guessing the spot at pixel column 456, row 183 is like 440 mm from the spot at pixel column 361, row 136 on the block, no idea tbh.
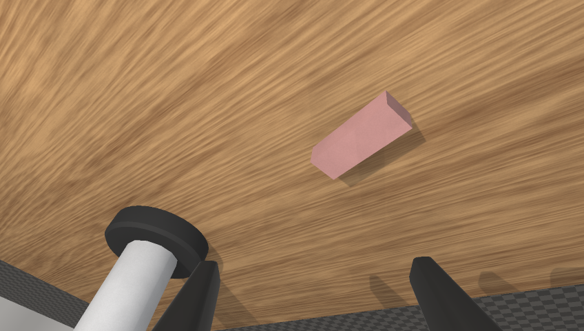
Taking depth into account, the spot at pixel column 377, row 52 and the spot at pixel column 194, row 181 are 155 mm apart.
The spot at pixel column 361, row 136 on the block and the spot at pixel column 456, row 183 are 75 mm apart.
